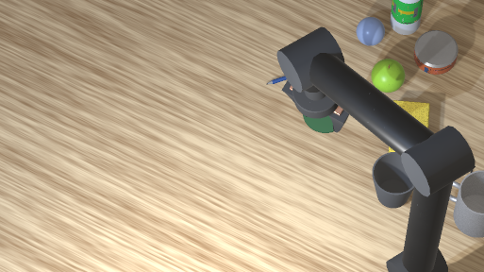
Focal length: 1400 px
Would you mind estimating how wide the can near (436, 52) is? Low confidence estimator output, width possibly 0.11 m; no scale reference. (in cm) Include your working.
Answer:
Distance ≈ 272.5 cm
Opposite edges: (414, 52), (457, 52)
Size in the image = 457 - 414 = 43 px
Real size = distance · size in the image / focal length = 272.5 · 43 / 1400 = 8.4 cm
